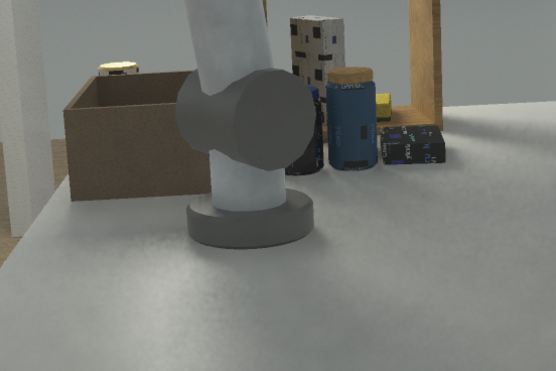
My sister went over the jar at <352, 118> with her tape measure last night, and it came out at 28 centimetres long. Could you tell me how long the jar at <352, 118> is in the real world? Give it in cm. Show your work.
Physical size ≈ 28.0 cm (given)
No estimate is needed, so the answer is 28.0 cm.
